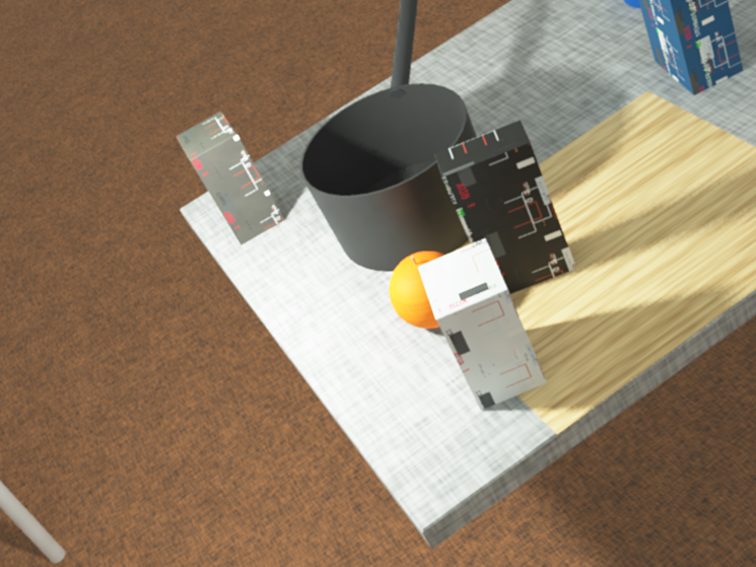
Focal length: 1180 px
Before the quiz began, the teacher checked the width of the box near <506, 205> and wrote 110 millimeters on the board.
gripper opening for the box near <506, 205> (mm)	110
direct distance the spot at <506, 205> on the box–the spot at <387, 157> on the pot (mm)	399
